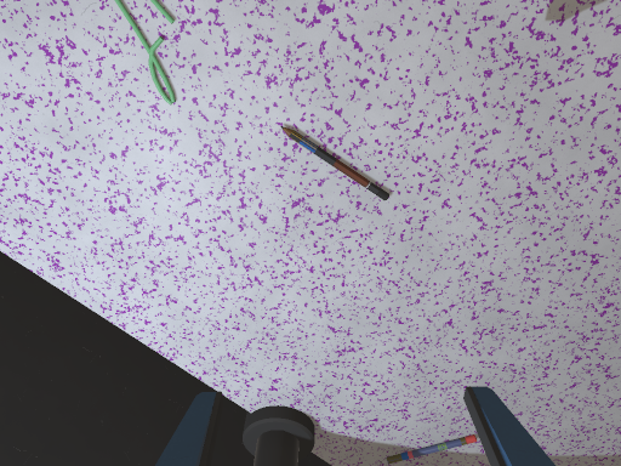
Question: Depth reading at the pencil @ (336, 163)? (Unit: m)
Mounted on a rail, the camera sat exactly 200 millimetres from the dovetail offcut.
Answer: Depth: 0.331m.

